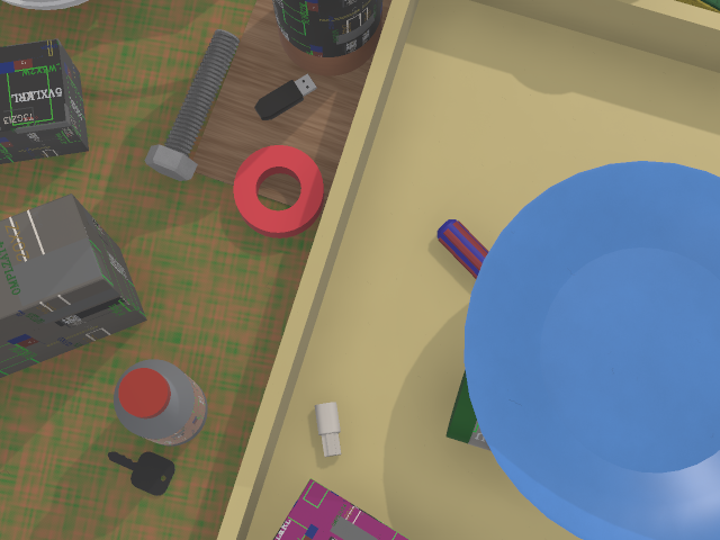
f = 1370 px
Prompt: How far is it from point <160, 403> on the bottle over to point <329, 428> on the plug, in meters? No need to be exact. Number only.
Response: 0.15

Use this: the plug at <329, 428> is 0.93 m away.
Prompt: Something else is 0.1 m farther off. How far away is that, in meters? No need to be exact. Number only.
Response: 1.03

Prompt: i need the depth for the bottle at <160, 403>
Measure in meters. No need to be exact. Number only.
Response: 0.83

